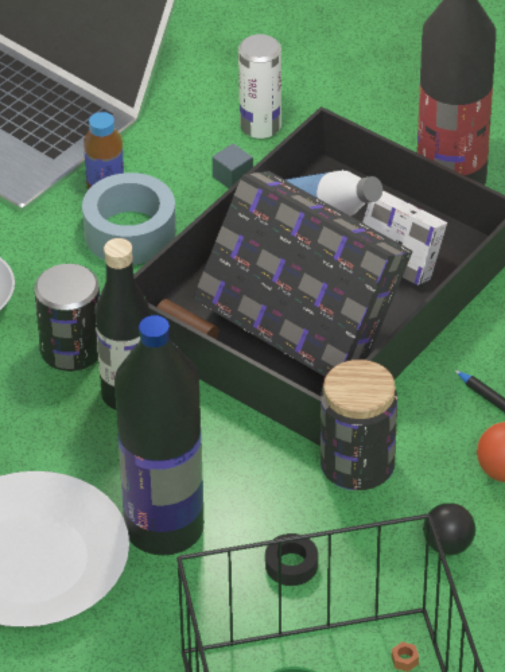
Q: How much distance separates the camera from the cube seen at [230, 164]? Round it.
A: About 3.3 metres.
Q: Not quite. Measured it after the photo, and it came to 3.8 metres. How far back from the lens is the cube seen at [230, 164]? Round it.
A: That's given as 3.8 metres.
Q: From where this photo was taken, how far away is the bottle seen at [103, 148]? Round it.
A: That's 3.8 metres.
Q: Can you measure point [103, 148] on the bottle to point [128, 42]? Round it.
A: I get 0.2 metres.
